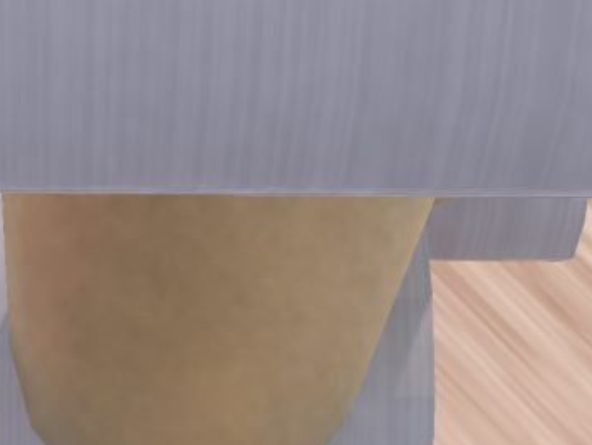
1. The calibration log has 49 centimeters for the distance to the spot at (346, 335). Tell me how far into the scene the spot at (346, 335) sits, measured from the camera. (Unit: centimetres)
Depth: 49 cm.
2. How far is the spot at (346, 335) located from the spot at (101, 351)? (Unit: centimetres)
Straight line: 3.9 cm.
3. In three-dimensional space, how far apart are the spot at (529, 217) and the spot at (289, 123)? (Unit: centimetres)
43.2 cm
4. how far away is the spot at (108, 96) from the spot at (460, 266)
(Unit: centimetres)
Straight line: 66 cm.
